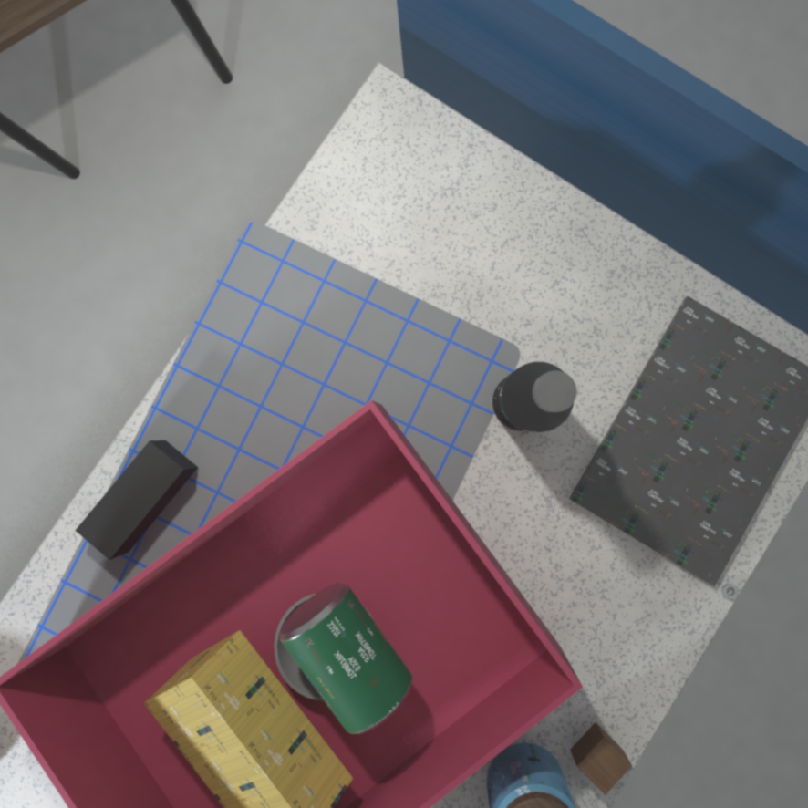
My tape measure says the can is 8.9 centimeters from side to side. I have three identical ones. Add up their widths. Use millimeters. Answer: 267
